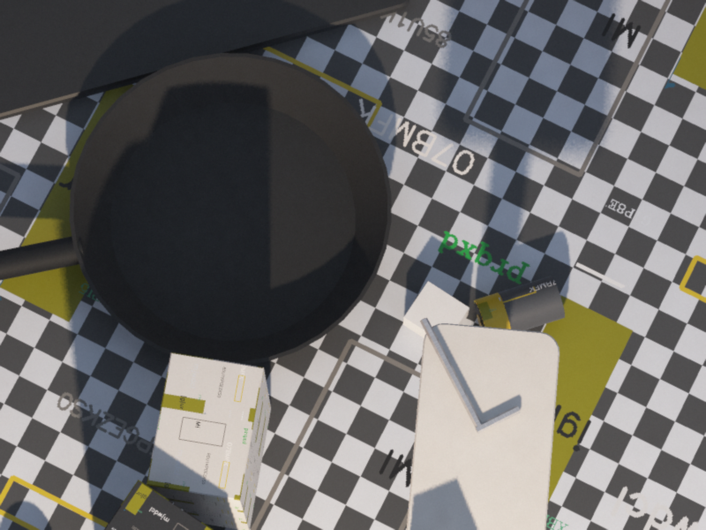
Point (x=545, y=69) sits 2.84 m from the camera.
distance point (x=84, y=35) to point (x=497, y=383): 0.68 m
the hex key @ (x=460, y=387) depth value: 2.41 m
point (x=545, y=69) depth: 2.84 m
